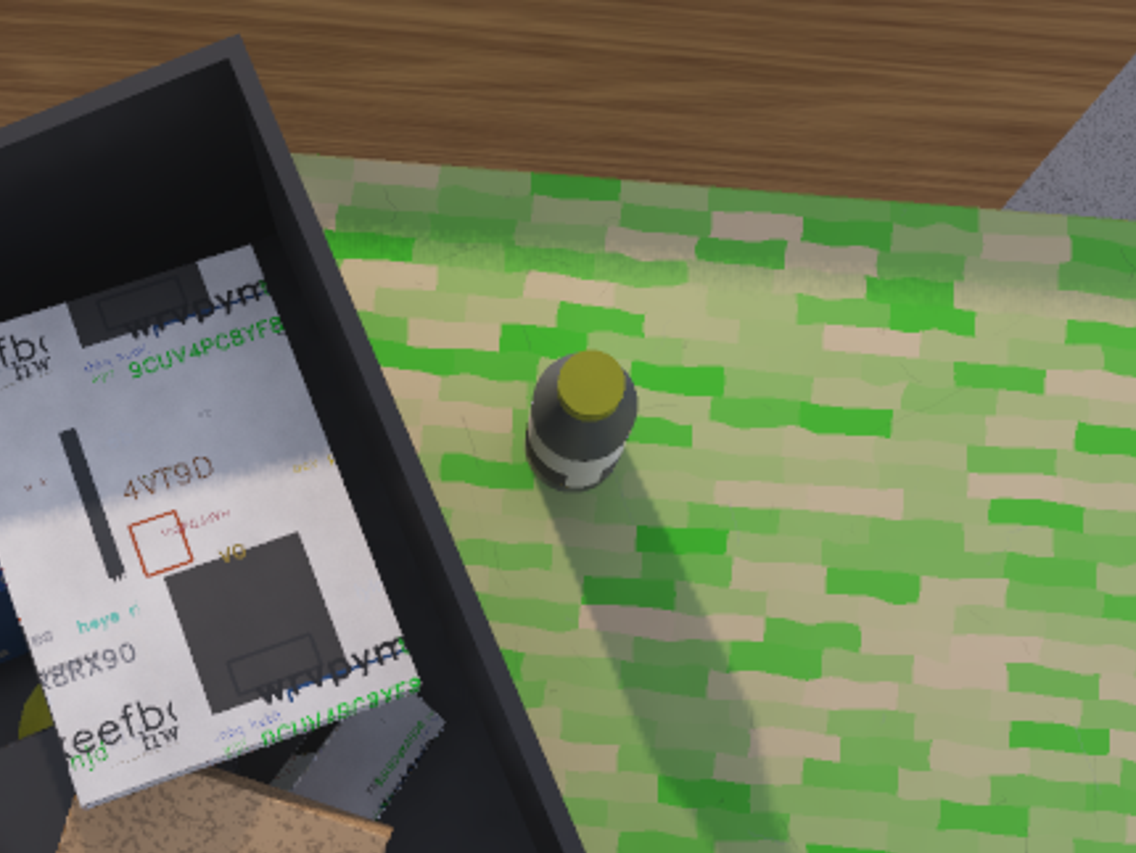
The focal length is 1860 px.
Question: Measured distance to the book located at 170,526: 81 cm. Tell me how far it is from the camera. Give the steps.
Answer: Distance = 81.0 cm (given)
There's nothing to calculate: the depth is 81.0 cm.
